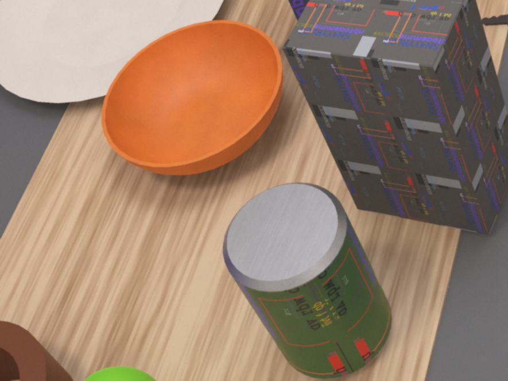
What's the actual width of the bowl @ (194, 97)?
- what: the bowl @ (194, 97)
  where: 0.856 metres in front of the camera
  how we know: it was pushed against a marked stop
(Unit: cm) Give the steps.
Depth = 85.6 cm (as stated)
Opposite edges: (105, 138), (280, 61)
Size in pixels = √((280 - 105)² + (138 - 61)²) = 191 px
Focal length ≈ 1170 px
Physical size = depth × size in pixels / focal length = 85.6 × 191 / 1170 = 14.0 cm
